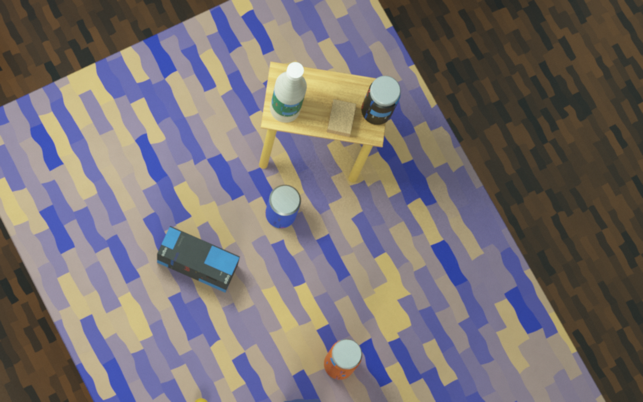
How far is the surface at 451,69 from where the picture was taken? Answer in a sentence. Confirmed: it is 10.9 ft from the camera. It's 10.9 ft.
